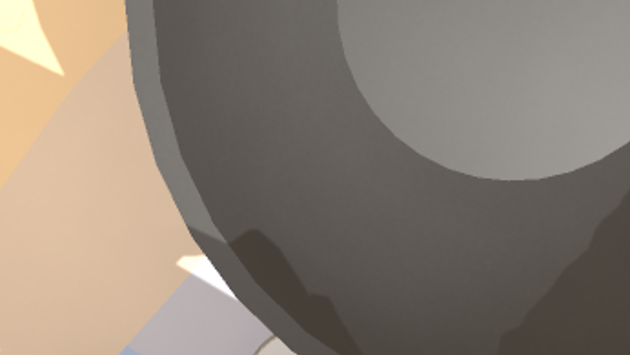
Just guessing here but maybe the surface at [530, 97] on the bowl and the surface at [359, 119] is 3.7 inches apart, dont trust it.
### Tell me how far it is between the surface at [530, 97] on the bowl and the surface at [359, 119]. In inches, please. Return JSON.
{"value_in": 1.1}

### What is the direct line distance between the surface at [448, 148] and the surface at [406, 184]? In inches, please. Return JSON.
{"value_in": 0.4}

